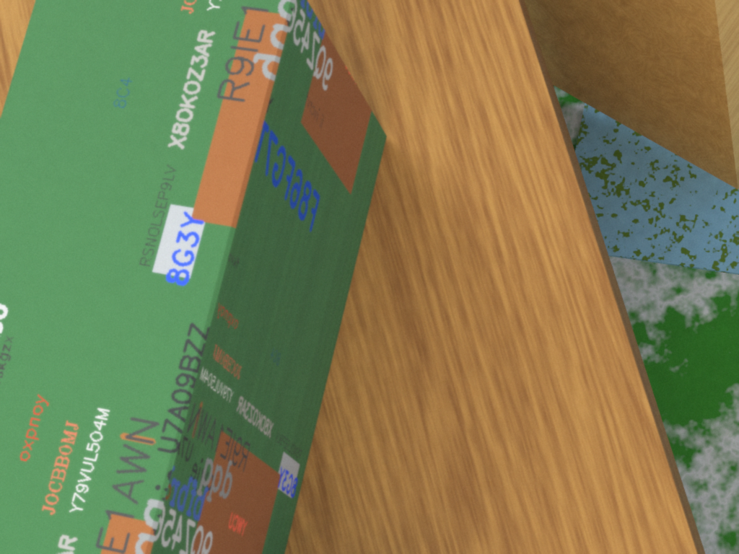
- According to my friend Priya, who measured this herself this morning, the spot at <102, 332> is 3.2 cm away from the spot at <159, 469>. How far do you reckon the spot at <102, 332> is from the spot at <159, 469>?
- 3.2 cm
